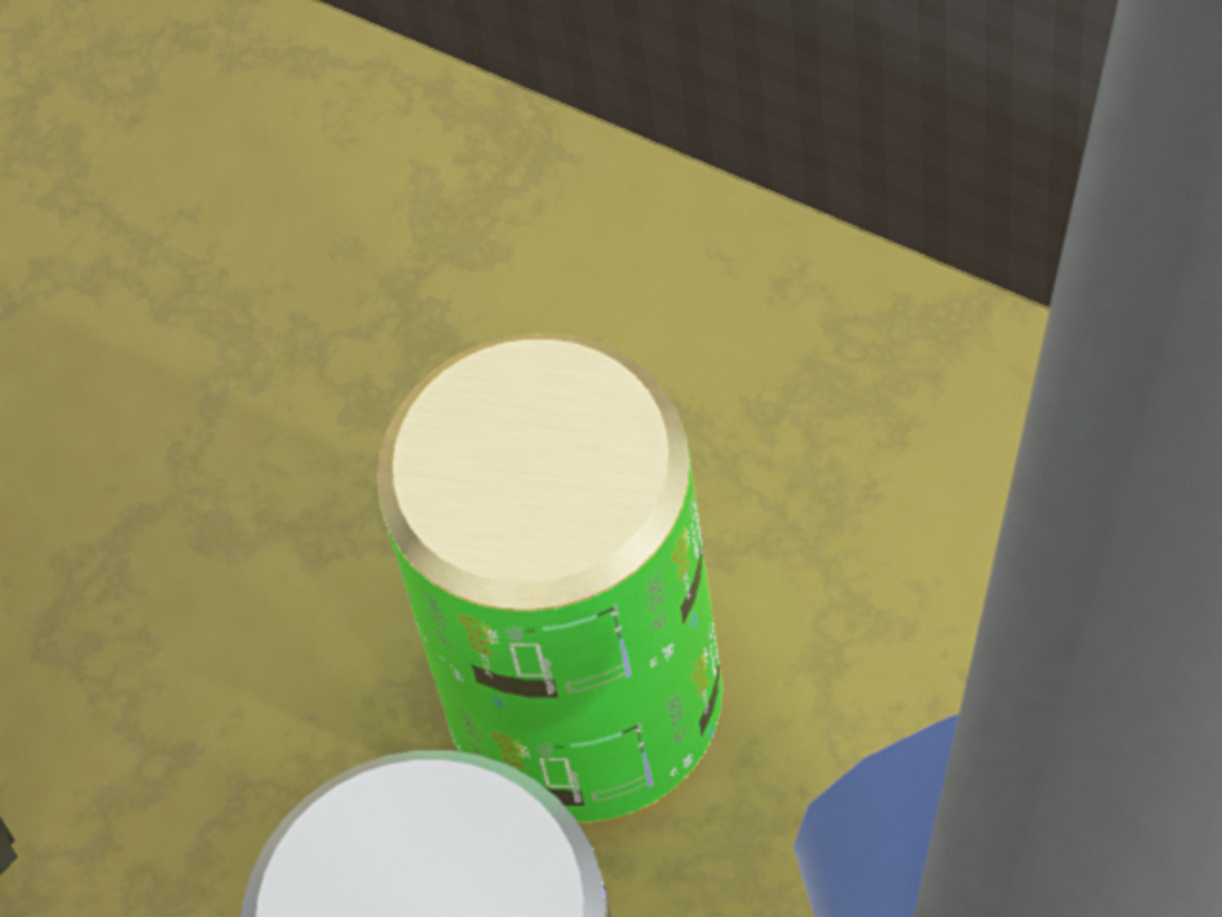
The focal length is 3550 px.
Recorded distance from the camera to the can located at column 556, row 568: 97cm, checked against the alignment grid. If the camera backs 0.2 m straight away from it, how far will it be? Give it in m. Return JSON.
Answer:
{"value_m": 1.17}
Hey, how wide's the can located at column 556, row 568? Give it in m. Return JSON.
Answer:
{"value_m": 0.085}
